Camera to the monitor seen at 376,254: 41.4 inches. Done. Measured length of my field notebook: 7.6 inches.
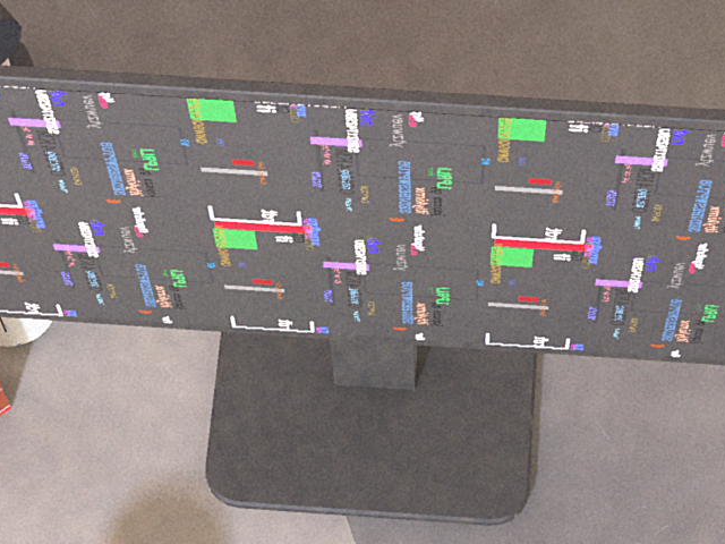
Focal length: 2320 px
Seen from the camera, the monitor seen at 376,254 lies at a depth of 41.4 inches.
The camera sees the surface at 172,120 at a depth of 37.3 inches.
